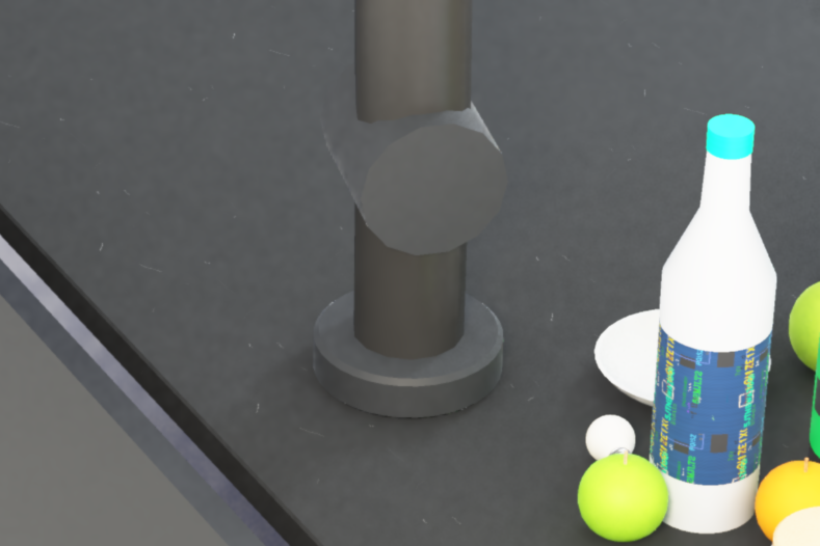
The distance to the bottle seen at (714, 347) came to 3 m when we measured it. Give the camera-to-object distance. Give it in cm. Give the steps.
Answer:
Depth = 300.0 cm (given)
So the depth is 300.0 cm.
